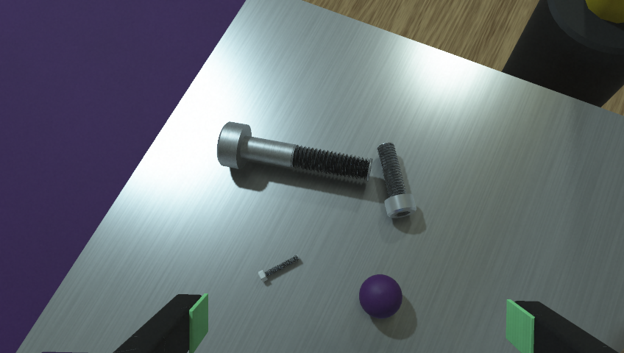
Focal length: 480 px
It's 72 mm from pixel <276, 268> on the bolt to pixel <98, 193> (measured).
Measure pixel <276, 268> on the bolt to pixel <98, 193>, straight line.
72 mm
